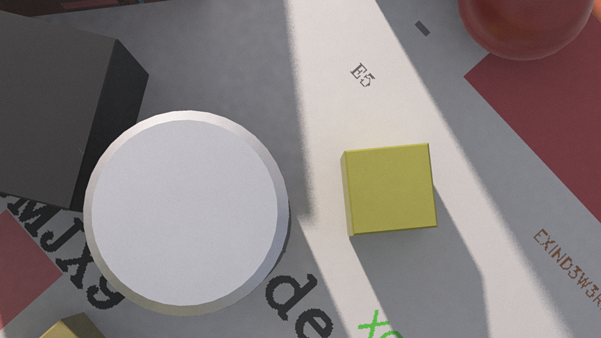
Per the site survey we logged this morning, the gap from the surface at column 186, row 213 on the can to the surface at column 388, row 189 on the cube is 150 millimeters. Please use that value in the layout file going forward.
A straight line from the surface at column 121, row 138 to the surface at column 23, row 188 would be 86 millimeters long.
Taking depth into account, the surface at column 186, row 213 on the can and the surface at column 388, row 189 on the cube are 150 millimeters apart.
